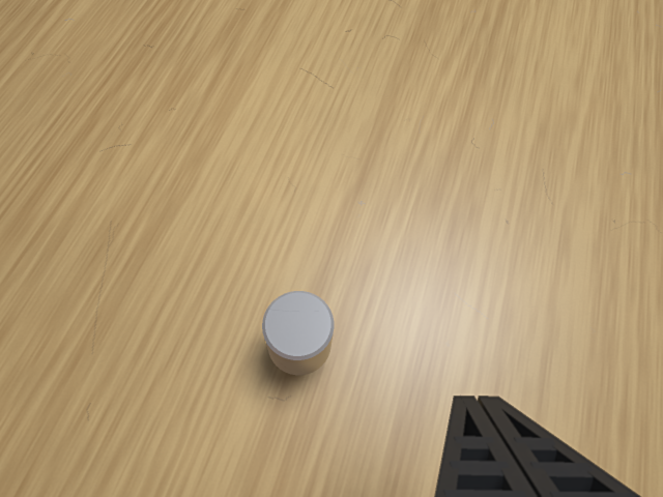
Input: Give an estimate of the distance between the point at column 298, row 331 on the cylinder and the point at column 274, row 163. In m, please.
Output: 0.089 m.
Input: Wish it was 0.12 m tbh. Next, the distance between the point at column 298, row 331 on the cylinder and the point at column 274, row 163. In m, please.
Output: 0.089 m.
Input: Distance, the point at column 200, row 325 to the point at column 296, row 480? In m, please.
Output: 0.064 m.
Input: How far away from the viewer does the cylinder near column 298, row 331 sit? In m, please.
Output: 0.156 m.
